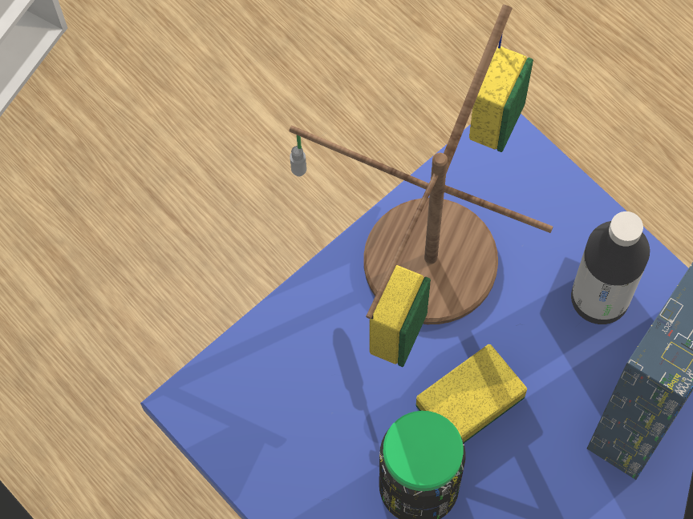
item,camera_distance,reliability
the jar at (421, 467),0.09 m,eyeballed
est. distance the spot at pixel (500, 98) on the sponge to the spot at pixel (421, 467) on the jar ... 0.35 m
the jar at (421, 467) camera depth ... 1.43 m
